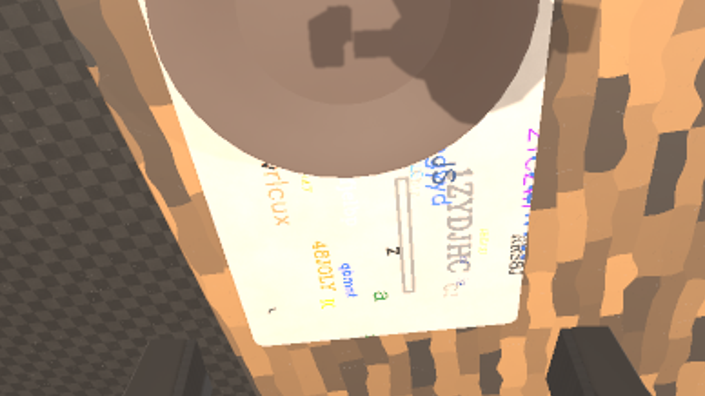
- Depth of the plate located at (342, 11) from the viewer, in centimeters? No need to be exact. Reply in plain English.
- The depth of the plate located at (342, 11) is 37 cm.
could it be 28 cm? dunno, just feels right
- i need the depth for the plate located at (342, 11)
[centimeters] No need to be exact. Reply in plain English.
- The distance from the camera to the plate located at (342, 11) is 37 cm.
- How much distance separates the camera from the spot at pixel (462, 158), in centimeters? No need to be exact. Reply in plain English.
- The z-distance from the camera to the spot at pixel (462, 158) is 45 cm.
